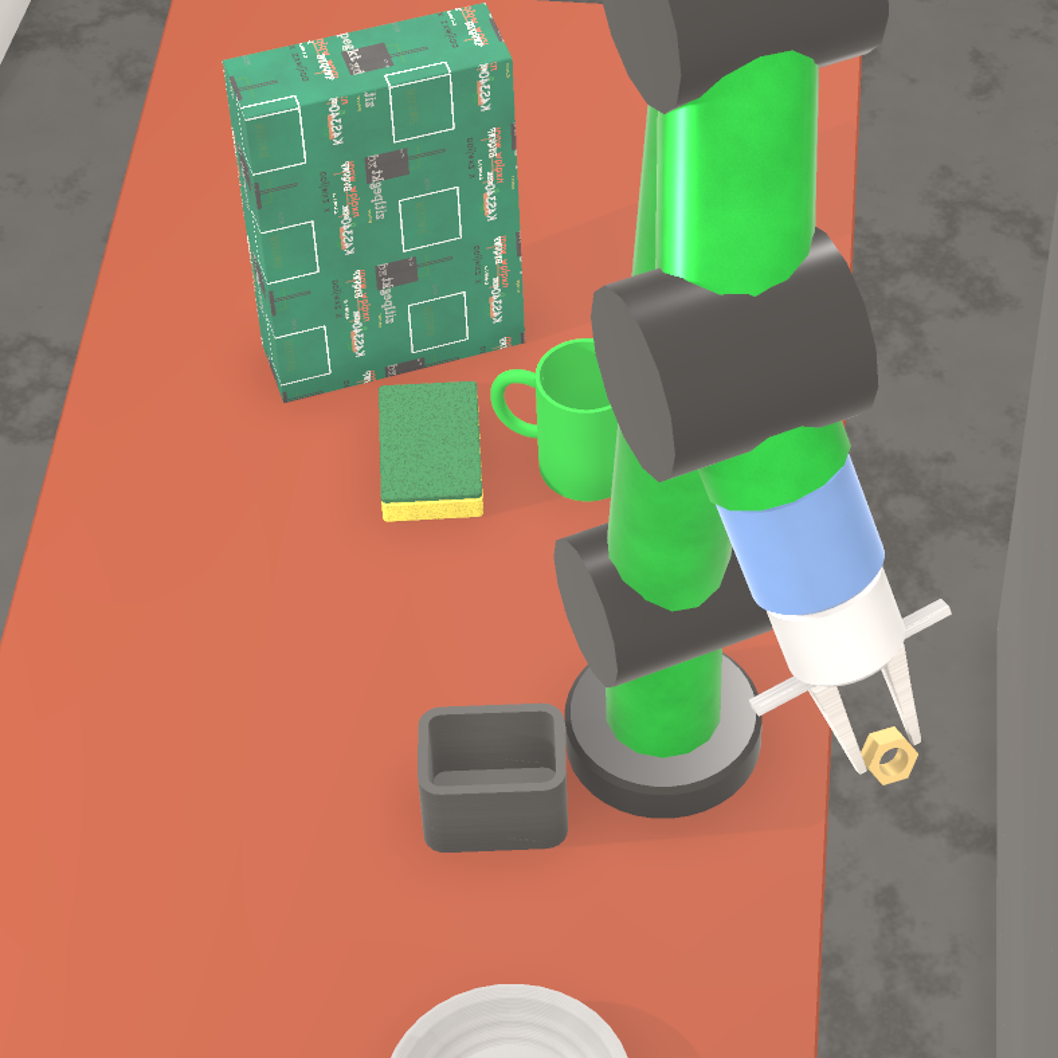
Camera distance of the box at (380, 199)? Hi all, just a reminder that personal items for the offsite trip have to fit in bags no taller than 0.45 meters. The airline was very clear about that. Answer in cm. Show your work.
Real size ≈ 19.5 cm
Opposite edges: (244, 222), (517, 183)
Apparent size = √((517 - 244)² + (222 - 183)²) = 276 px
Focal length ≈ 3080 px
Distance = focal length · real size / apparent size = 3080 · 19.5 / 276 = 217.6 cm
